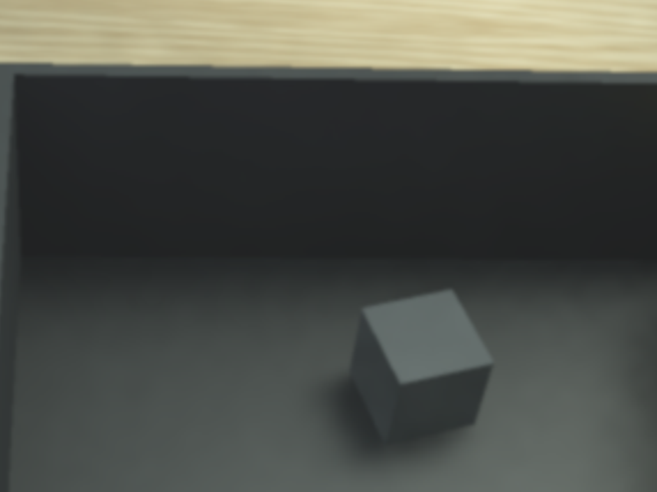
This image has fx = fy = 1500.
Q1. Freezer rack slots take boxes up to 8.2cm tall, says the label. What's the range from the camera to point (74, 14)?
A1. 53.9cm

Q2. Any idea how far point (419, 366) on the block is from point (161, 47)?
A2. 18.4cm

